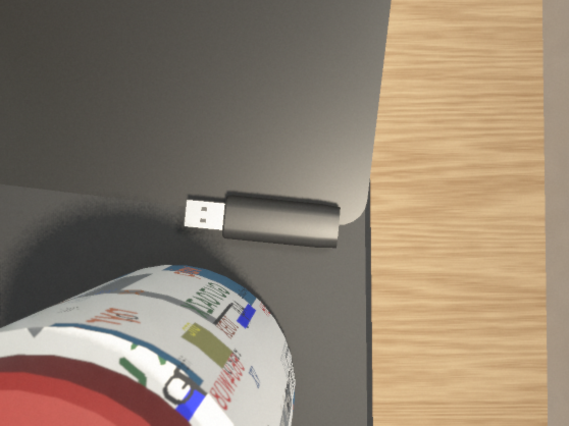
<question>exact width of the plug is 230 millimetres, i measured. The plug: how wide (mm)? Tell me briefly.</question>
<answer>It looks closer to 13 millimetres, so I'd double-check that 230 millimetres.</answer>
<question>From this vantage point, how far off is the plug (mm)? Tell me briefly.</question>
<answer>It's 212 millimetres away.</answer>
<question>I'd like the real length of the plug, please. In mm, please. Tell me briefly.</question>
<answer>I'd say 46 millimetres.</answer>
